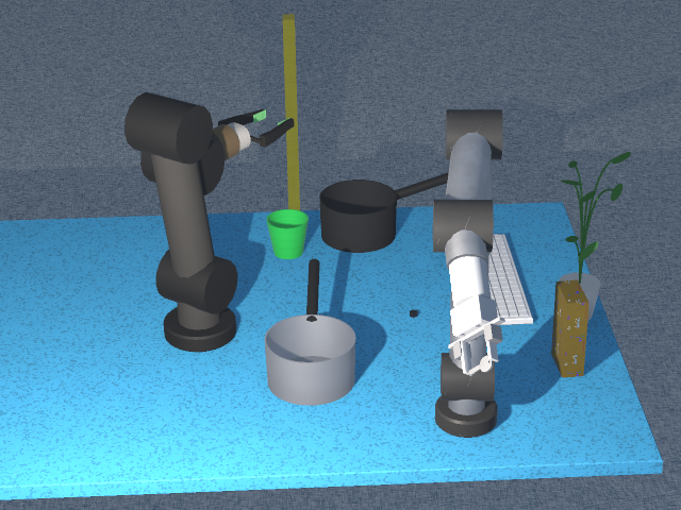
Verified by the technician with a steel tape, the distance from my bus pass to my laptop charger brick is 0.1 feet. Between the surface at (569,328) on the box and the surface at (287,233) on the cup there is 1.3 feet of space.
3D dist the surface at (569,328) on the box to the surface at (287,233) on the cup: 1.3 feet
